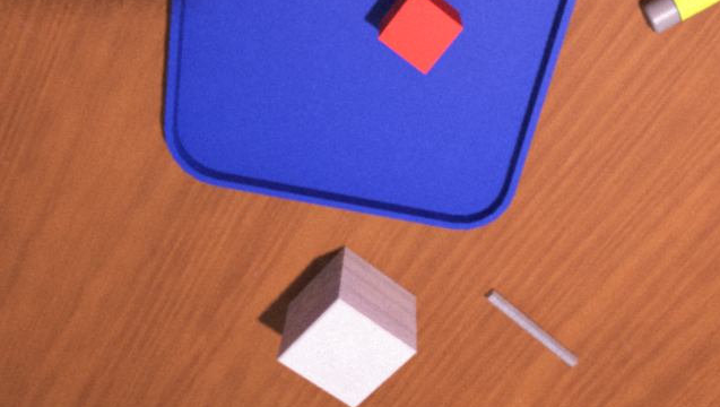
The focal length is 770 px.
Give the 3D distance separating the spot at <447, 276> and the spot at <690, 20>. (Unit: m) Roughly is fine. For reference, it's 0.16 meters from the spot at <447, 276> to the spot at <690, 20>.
0.16
